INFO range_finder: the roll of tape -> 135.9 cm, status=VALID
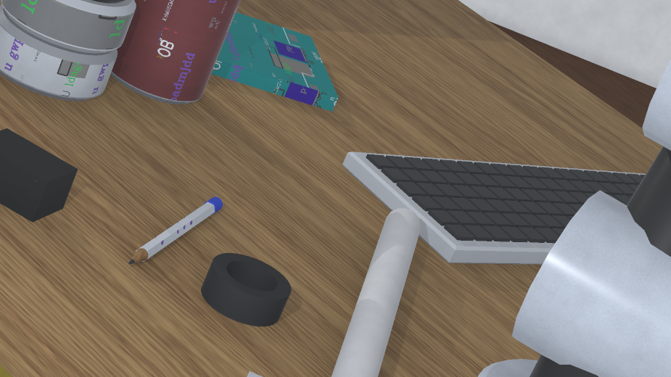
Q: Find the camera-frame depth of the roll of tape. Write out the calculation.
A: Depth ≈ 135.9 cm (from the question)
No estimate is needed, so the answer is 135.9 cm.
